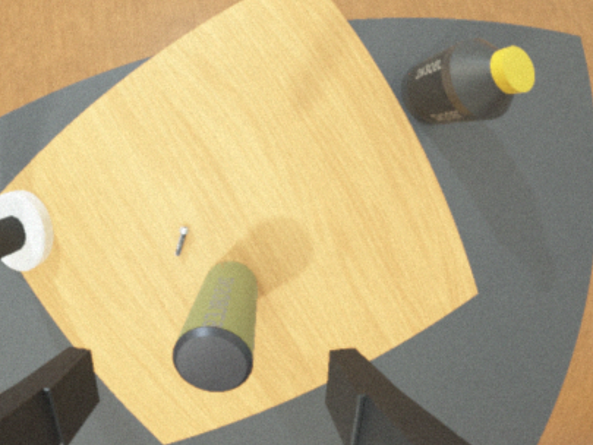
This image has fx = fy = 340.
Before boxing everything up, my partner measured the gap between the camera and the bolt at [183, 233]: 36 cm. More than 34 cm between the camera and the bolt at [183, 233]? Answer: yes
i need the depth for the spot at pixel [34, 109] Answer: 31.8 cm
